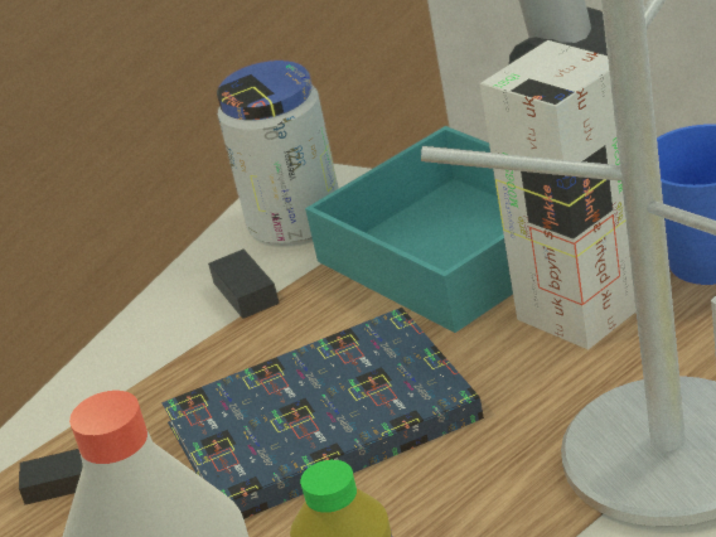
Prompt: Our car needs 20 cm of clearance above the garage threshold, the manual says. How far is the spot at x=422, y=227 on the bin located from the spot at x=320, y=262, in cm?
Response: roughly 8.9 cm

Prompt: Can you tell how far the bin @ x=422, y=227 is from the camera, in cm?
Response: roughly 136.7 cm

